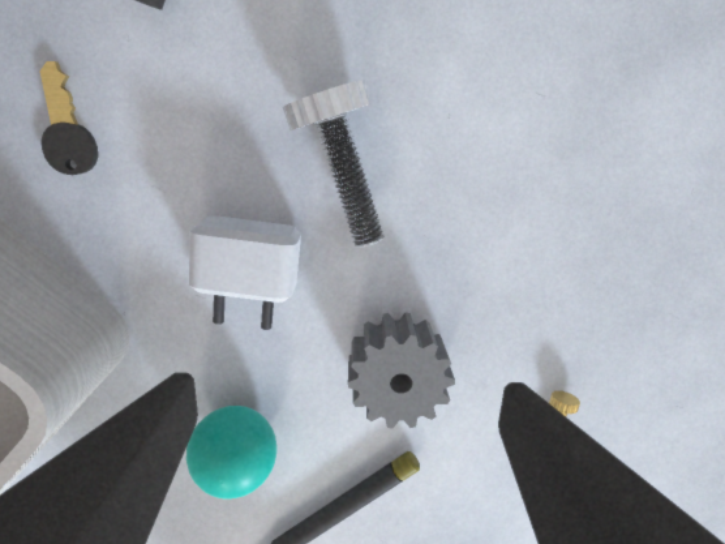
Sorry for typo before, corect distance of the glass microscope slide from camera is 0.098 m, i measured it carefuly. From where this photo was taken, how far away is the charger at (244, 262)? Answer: Approximately 0.174 m
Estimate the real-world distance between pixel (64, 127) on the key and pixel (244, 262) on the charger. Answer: Approximately 0.083 m
